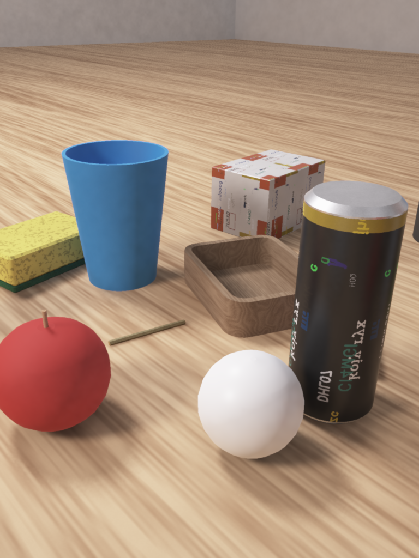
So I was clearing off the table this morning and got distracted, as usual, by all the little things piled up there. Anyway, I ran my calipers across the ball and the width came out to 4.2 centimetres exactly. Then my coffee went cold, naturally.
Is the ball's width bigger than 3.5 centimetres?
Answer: Yes
